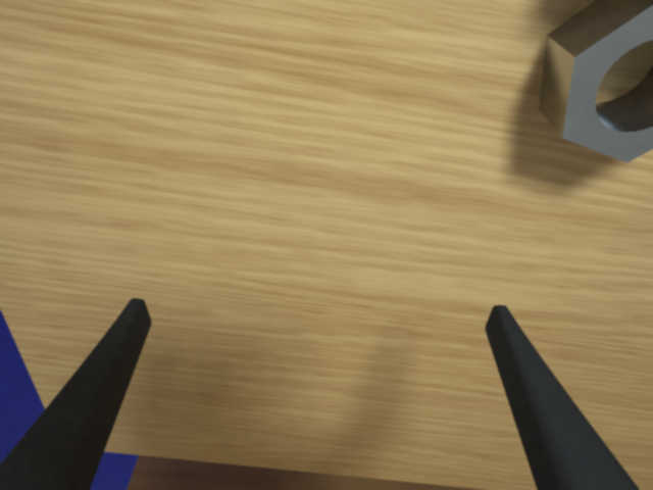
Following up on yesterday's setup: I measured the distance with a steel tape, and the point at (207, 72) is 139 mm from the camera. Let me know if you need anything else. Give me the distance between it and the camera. 139 mm
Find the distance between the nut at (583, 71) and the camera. 116 mm
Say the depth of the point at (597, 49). 112 mm
